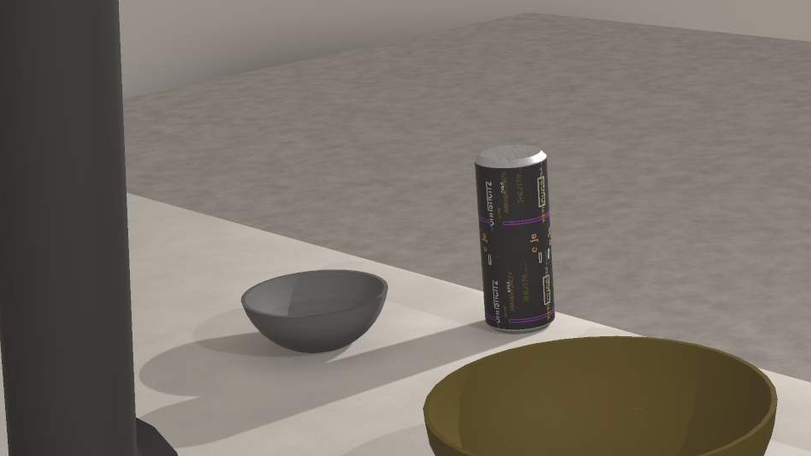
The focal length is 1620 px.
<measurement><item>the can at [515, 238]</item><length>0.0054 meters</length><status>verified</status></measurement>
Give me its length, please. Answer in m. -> About 0.14 meters, going by the photo. Is 0.0054 meters a typo?
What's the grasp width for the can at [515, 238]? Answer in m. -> 0.052 meters
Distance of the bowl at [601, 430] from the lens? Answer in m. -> 0.983 meters
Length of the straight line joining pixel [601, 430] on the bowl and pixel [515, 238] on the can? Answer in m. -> 0.242 meters
